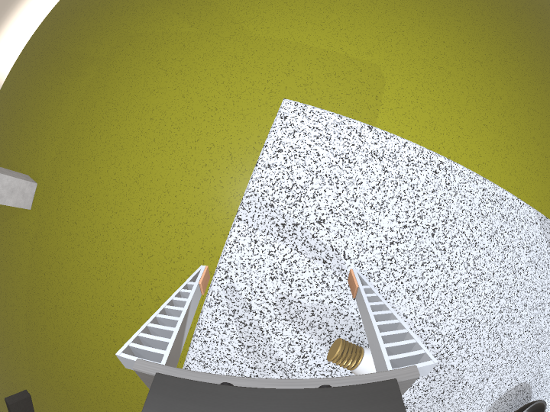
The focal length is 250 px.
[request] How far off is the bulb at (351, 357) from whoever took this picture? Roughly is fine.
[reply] That's 5 in.
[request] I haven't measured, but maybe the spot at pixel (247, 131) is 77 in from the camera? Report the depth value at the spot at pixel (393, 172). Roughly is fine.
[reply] Estimated at 6 in.
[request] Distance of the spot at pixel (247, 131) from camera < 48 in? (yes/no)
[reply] Yes.
